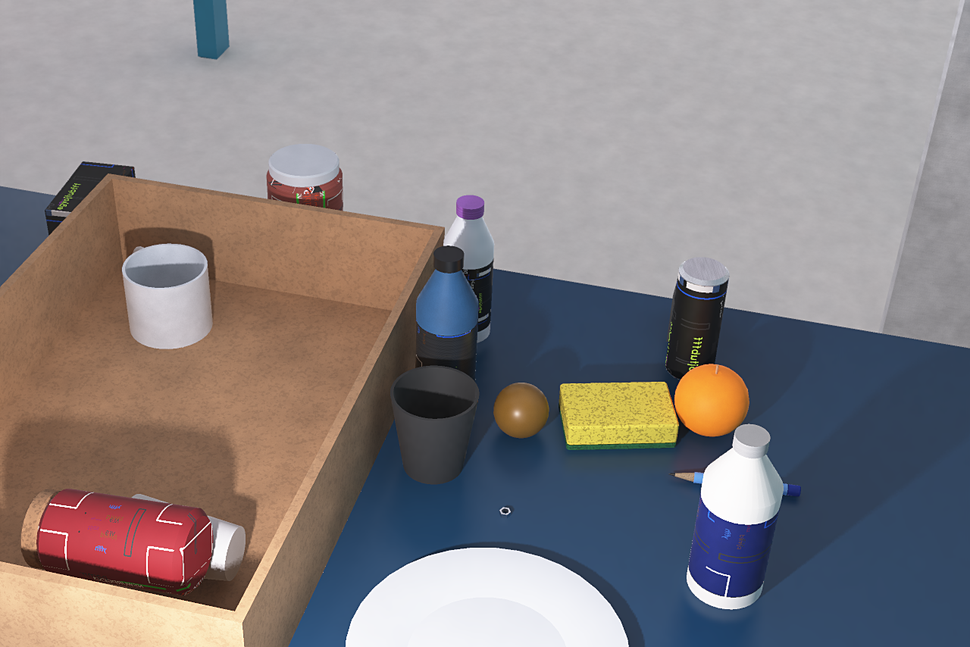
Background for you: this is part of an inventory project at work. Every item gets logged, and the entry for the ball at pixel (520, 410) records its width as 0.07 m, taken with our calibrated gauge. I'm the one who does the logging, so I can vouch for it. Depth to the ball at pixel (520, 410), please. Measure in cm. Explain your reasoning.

Actual span = 7.0 cm (from the question)
Endpoints: (493, 410), (548, 410)
Span in pixels = 548 - 493 = 55 px
Focal length ~ 1410 px
Depth = focal length * actual span / span in pixels = 1410 * 7.0 / 55 = 179.5 cm
